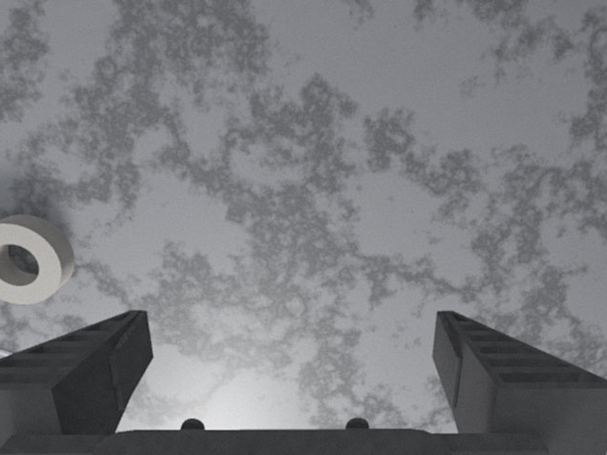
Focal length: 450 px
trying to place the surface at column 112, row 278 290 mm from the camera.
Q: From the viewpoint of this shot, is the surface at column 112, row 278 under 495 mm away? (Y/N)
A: Y.
